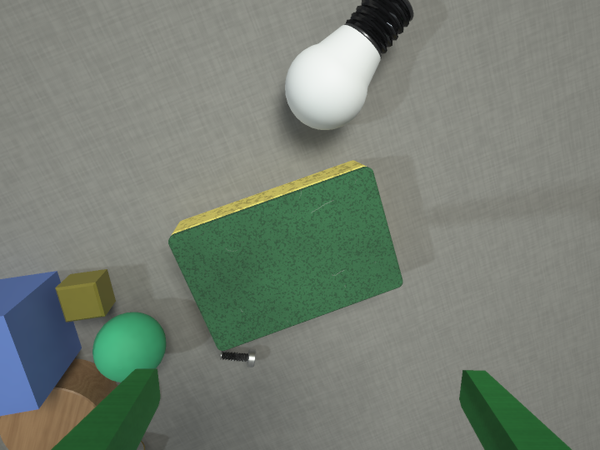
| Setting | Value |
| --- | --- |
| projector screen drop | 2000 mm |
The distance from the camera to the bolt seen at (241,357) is 257 mm.
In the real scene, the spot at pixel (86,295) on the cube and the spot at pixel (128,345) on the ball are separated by 37 mm, point to point.
